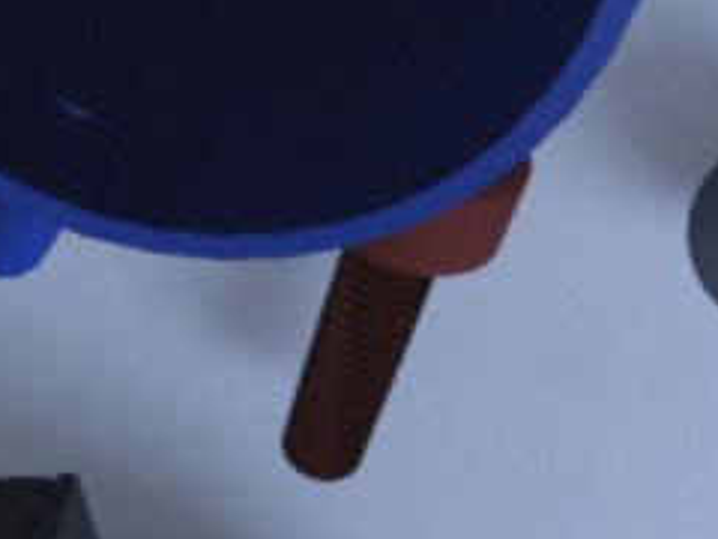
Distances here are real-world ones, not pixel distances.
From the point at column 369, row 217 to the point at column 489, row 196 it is 74 mm.
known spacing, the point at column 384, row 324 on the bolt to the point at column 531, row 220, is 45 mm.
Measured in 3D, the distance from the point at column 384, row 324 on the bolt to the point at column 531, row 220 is 45 mm.
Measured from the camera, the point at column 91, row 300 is 241 mm away.
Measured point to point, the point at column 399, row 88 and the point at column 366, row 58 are 12 mm apart.
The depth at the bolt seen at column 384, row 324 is 202 mm.
